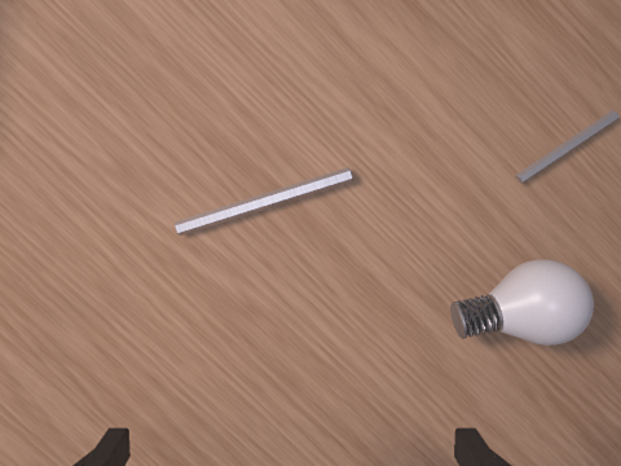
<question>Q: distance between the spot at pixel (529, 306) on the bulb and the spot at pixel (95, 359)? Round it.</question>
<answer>approx. 20 cm</answer>
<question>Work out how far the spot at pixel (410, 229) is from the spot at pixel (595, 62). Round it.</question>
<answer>approx. 11 cm</answer>
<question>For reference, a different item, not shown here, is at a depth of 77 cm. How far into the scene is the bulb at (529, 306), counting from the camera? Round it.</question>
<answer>approx. 21 cm</answer>
